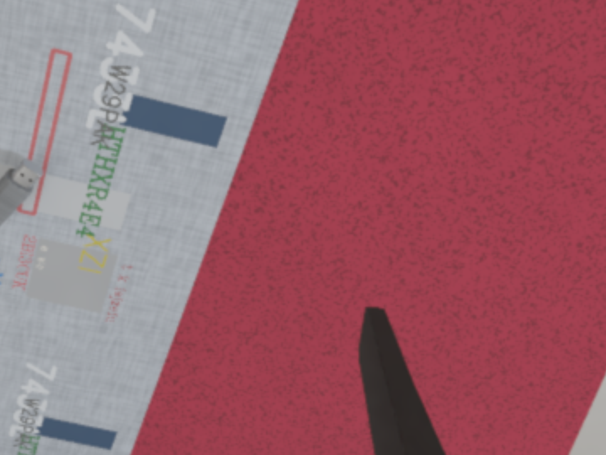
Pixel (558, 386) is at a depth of 23.5 inches.
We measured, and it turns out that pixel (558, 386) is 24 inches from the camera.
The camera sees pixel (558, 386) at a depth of 24 inches.
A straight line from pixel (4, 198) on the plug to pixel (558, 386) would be 12.9 inches long.
